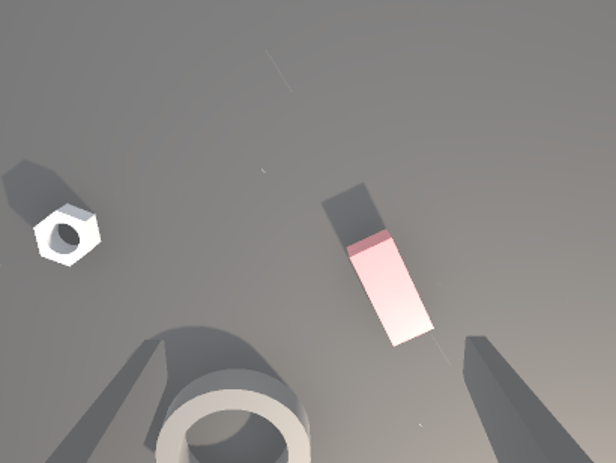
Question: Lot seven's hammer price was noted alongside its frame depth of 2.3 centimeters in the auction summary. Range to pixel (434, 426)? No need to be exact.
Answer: 39 centimeters

